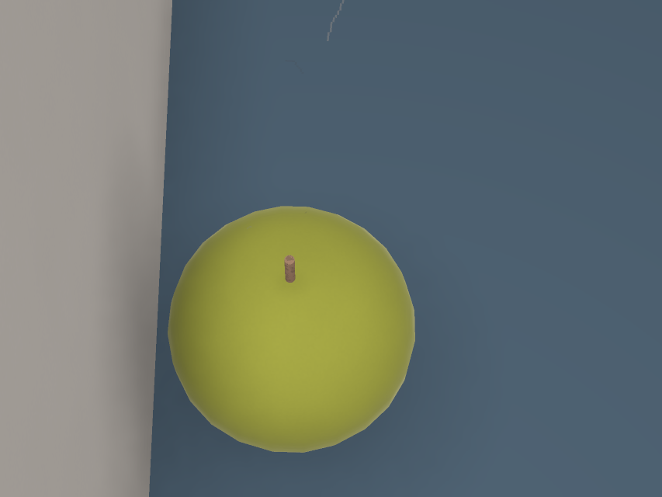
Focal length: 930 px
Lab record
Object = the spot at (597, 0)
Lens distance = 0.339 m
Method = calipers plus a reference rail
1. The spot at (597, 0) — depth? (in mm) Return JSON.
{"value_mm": 339}
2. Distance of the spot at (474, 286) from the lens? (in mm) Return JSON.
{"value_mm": 284}
